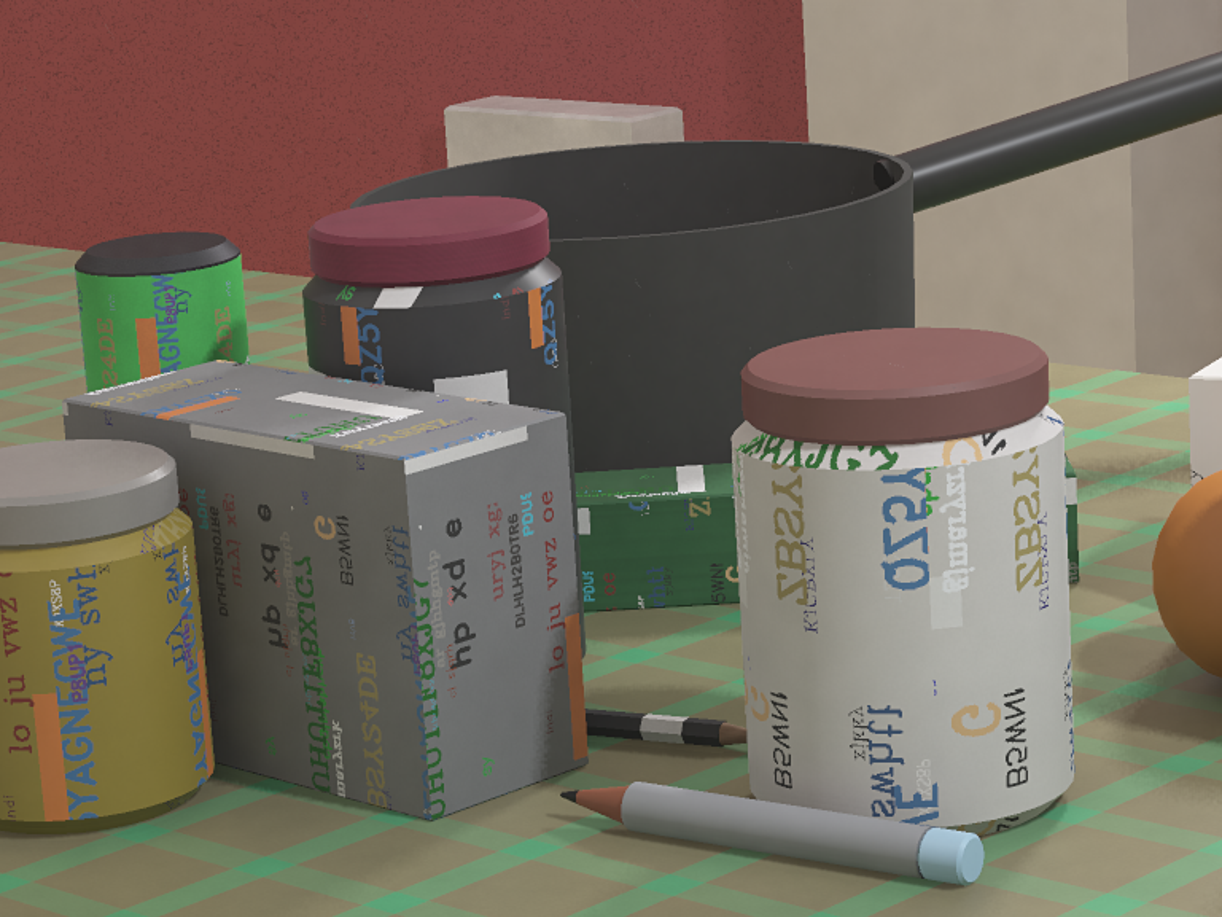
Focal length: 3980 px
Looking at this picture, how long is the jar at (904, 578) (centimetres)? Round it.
14 cm

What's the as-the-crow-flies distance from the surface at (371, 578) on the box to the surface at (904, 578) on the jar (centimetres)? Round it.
15 cm

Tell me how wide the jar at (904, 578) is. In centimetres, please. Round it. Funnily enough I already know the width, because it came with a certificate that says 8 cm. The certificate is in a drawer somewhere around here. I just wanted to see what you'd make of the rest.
8 cm

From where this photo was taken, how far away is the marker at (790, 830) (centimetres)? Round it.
97 cm

